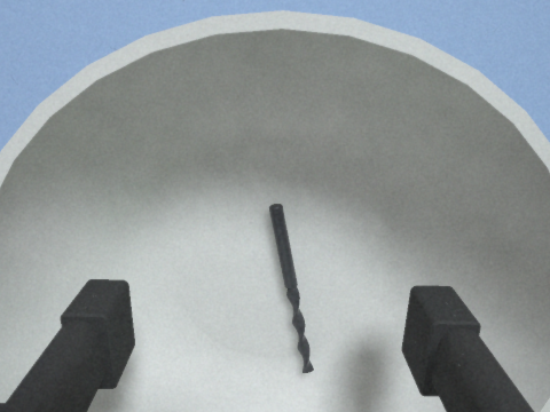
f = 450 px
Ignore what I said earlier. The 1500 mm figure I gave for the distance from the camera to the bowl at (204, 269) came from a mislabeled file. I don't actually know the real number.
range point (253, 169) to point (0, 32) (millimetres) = 76
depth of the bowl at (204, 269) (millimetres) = 138
